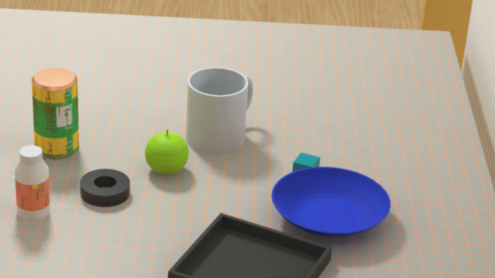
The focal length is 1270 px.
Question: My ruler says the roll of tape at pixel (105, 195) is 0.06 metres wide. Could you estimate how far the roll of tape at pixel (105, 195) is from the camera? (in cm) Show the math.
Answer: True size = 6.0 cm (given)
Opposite edges: (80, 187), (129, 187)
Size in the image = 129 - 80 = 49 px
Depth = focal length * true size / size in the image = 1270 * 6.0 / 49 = 155.5 cm
